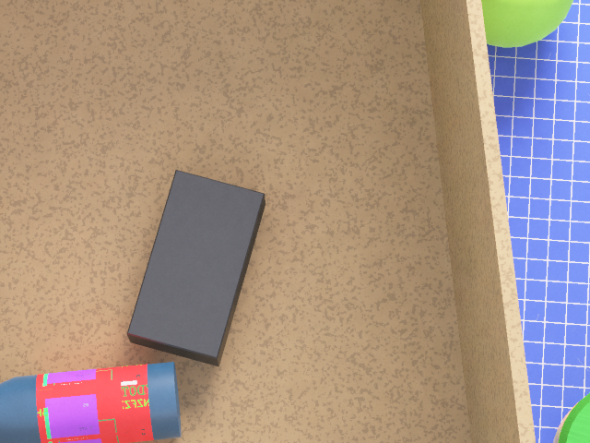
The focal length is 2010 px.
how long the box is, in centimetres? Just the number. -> 10.2
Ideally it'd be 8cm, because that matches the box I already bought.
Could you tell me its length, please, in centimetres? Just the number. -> 10.2
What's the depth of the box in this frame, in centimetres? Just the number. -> 114.6
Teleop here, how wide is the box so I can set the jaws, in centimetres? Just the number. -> 5.5
